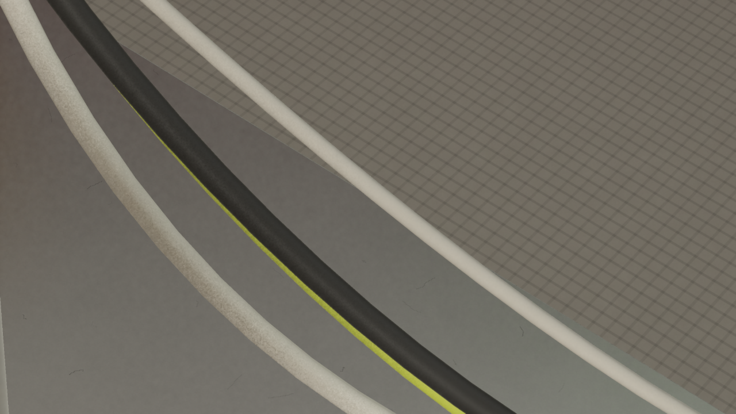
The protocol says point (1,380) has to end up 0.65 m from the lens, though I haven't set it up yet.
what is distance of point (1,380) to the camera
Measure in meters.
0.719 m
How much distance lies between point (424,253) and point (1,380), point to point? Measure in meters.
0.291 m
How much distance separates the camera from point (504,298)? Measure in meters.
0.569 m
